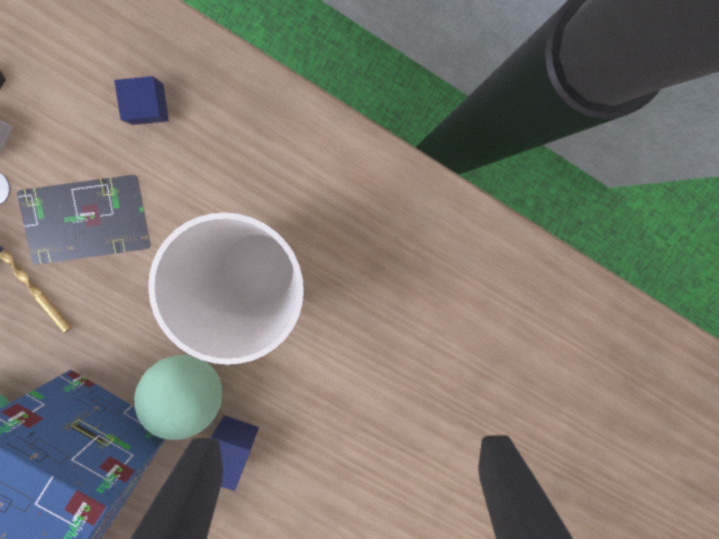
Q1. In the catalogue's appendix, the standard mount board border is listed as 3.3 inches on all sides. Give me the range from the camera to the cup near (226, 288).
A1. 13.2 inches

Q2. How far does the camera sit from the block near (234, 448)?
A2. 12.6 inches

